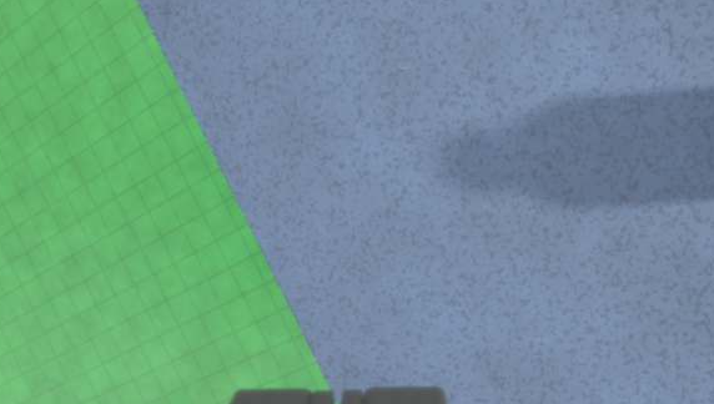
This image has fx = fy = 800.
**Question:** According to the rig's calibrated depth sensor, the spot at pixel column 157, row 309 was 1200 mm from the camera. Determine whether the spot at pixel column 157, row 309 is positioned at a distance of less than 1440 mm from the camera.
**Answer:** Yes.

